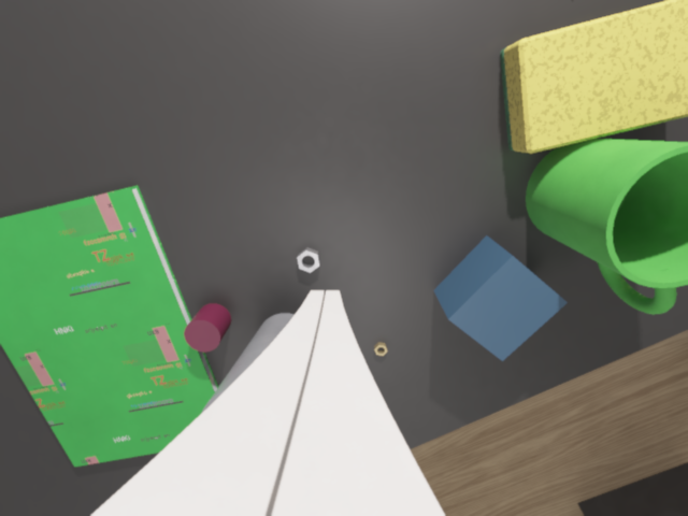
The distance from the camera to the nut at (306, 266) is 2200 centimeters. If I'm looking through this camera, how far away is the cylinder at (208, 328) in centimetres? I'd say 29 centimeters.
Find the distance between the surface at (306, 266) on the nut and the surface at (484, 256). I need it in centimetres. Approximately 13.5 centimeters.
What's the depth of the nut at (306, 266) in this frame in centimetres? Roughly 29.7 centimeters. The 2200 centimeters figure must have the wrong number or unit.
